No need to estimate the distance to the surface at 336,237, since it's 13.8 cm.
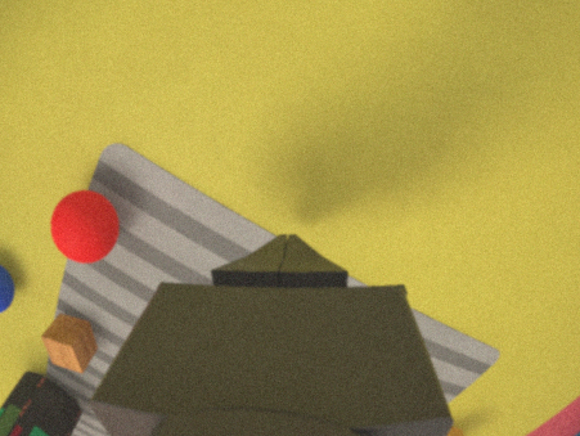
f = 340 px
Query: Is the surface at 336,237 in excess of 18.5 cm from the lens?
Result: no
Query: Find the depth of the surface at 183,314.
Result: around 7 cm
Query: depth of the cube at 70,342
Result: around 14.4 cm
